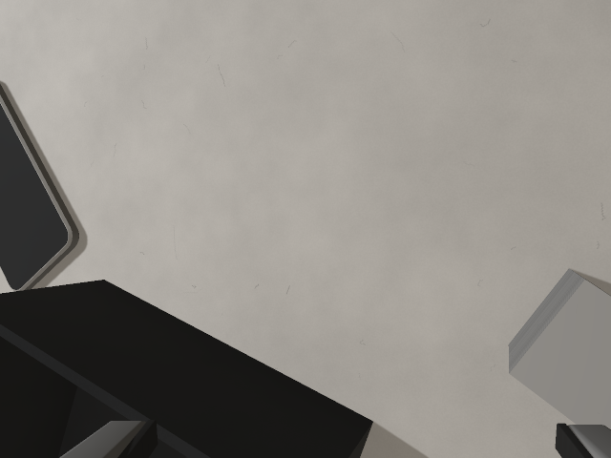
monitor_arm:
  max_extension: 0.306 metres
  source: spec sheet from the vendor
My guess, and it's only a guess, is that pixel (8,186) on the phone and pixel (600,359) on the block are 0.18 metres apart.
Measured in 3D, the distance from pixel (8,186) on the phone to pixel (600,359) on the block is 0.378 metres.
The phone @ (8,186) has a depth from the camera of 0.344 metres.
